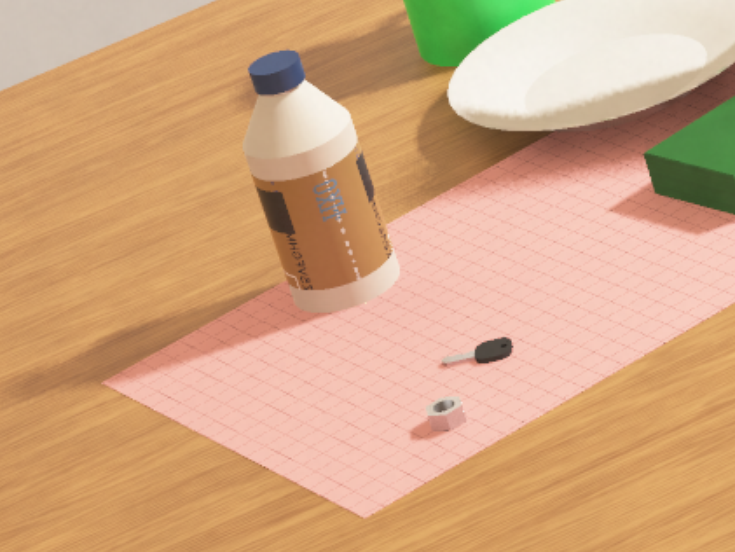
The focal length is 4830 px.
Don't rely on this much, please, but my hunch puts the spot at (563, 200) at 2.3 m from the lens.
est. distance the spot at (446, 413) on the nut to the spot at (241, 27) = 0.7 m.
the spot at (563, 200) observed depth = 2.8 m.
